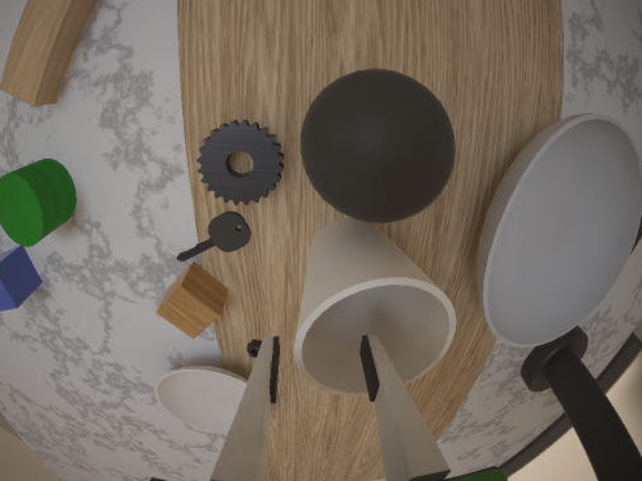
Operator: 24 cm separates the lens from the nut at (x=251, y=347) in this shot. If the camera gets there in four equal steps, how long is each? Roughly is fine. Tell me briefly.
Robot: Going by the figure you gave, it's 6 cm.
